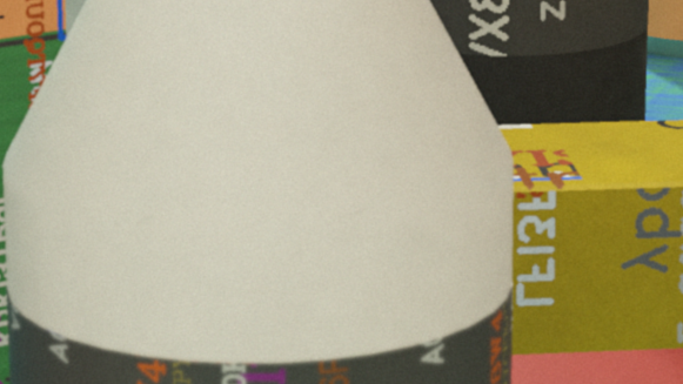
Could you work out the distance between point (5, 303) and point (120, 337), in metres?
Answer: My estimate is 0.178 metres.
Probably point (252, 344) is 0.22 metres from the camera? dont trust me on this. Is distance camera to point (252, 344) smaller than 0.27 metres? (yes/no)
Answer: No.
